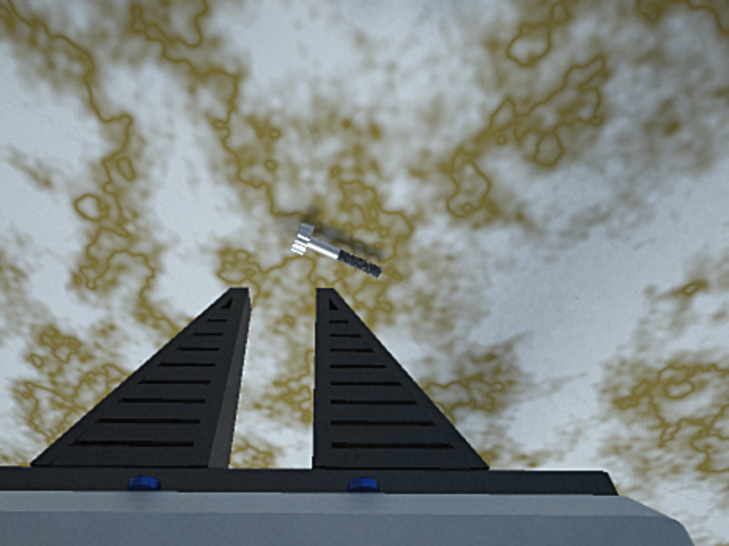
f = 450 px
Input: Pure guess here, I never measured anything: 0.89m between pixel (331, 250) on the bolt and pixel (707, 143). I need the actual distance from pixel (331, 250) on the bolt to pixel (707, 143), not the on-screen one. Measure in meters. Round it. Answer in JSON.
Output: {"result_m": 0.16}
